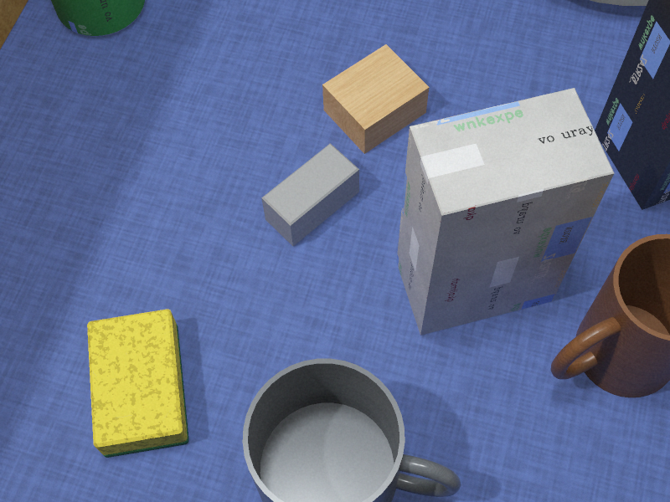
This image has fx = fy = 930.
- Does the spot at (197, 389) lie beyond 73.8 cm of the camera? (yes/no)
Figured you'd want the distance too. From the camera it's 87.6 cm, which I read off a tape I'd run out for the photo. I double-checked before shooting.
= yes
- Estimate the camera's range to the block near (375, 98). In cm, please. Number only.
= 96.3
